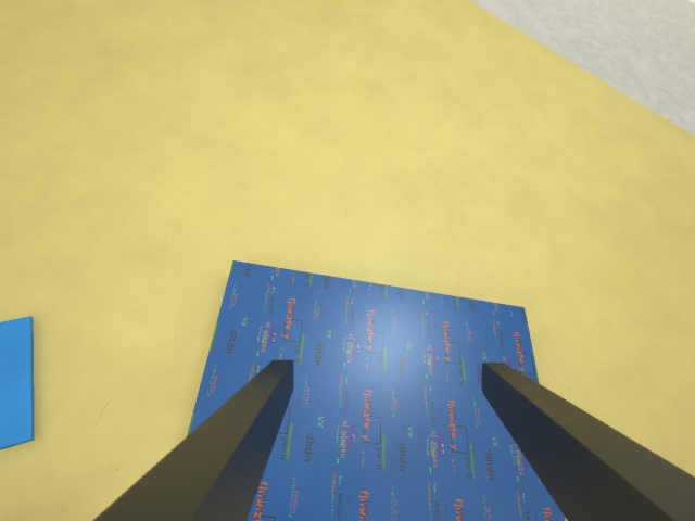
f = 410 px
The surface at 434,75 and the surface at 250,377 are 41.2 centimeters apart.
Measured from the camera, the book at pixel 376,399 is 24.7 centimeters away.
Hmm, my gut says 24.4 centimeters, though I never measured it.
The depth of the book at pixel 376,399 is 24.7 centimeters.
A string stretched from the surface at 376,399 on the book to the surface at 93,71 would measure 38.1 centimeters.
